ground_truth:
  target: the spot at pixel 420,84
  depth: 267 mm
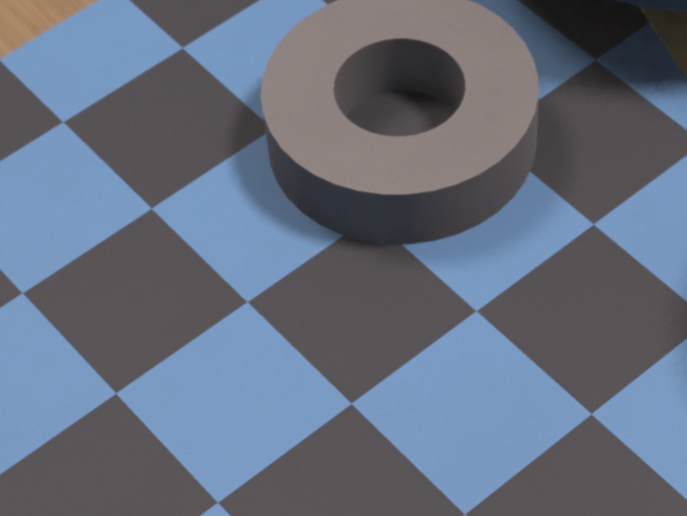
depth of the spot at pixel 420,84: 267 mm
